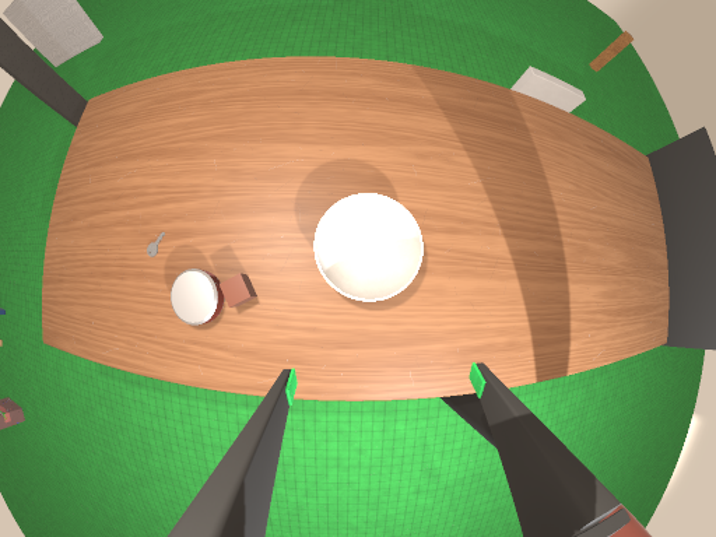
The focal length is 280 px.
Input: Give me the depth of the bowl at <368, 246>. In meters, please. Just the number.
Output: 0.424
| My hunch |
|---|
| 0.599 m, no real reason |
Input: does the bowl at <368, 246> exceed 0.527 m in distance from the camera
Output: no
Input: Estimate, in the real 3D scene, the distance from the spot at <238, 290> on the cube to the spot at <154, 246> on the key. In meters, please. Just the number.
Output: 0.197
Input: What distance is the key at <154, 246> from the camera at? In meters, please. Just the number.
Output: 0.394
